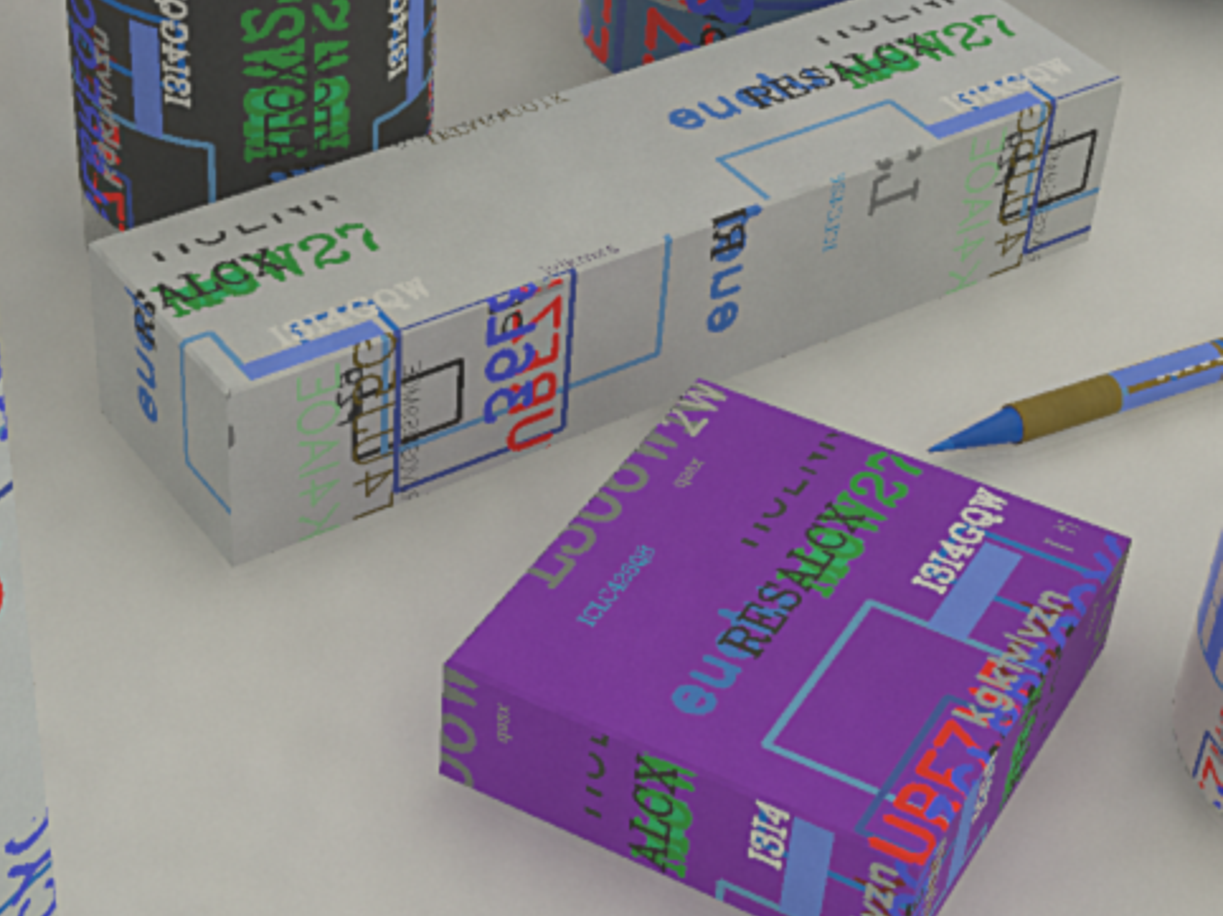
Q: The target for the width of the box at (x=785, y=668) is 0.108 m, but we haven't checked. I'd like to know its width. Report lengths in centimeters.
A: It's about 8.1cm across.
